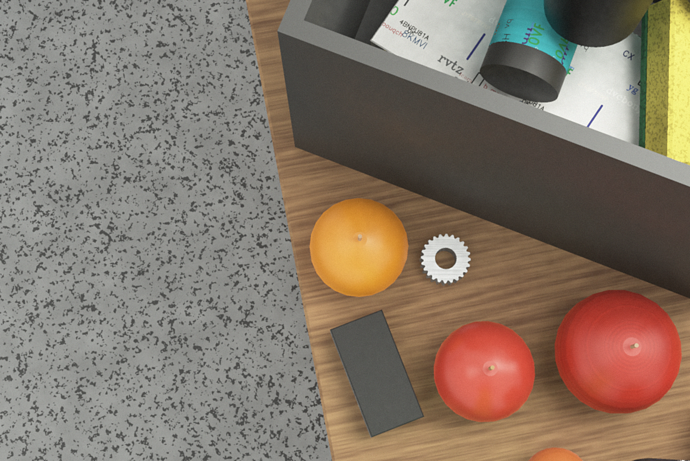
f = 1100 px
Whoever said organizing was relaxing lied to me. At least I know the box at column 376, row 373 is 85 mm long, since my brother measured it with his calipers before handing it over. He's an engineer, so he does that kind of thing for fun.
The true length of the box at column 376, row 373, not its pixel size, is 85 mm.
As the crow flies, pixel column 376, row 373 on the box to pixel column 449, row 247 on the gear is 113 mm.
